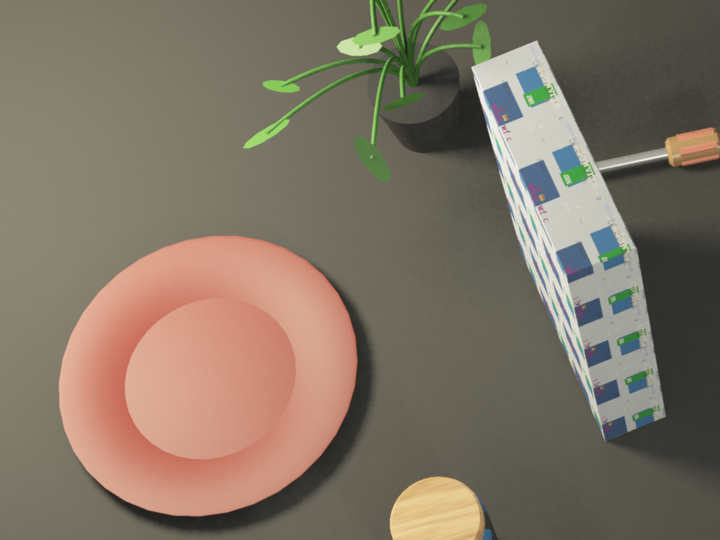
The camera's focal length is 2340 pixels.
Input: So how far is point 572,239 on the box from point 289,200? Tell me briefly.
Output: I get 1.5 ft.
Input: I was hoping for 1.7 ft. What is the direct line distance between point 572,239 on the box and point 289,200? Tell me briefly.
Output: Looks like 1.5 ft.
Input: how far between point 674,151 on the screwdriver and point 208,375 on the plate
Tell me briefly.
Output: About 1.4 ft, straight-line.
